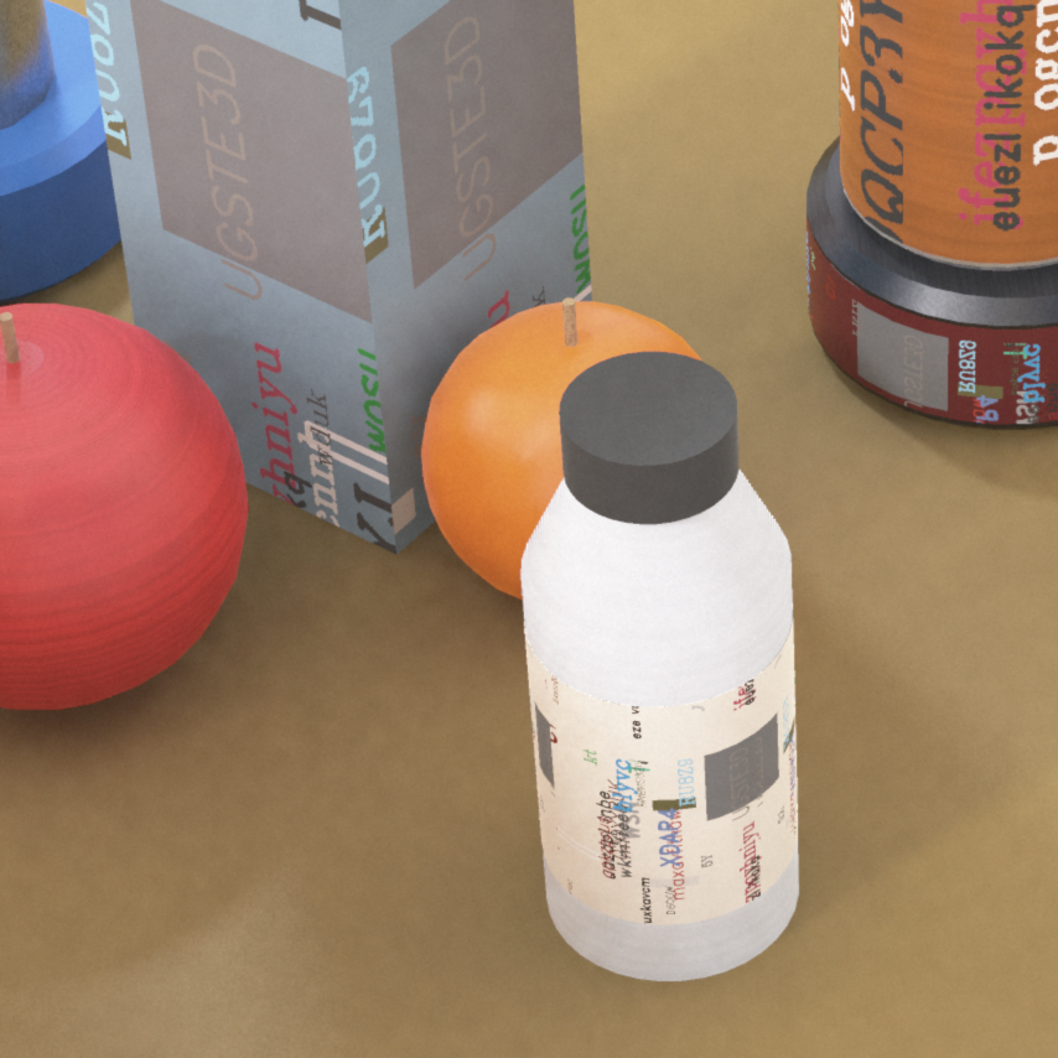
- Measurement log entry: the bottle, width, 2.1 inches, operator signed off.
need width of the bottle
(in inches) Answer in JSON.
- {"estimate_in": 2.1}
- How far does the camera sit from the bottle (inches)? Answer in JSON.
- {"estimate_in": 33.1}
